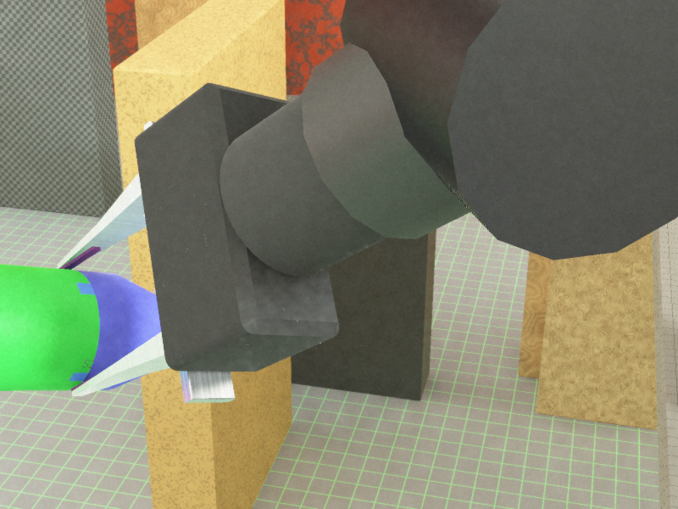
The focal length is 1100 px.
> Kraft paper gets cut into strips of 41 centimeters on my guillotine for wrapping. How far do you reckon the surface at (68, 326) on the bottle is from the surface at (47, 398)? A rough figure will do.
Going straight from the surface at (68, 326) on the bottle to the surface at (47, 398) covers 168 centimeters.
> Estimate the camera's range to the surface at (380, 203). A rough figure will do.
The z-distance from the camera to the surface at (380, 203) is 37 centimeters.
